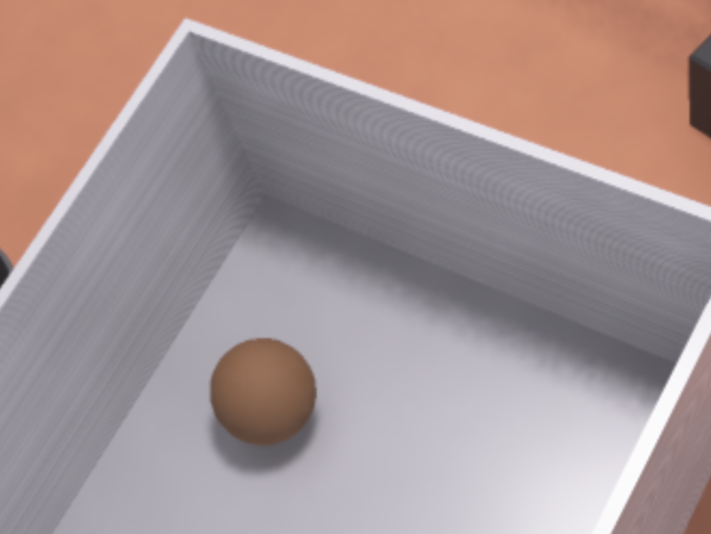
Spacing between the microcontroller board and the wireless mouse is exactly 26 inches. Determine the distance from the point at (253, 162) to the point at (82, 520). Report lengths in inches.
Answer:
My estimate is 8.7 inches.
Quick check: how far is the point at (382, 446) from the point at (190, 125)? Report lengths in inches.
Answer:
Close to 7.8 inches.
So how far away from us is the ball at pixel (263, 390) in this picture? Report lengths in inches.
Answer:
The ball at pixel (263, 390) sits about 32 inches away.
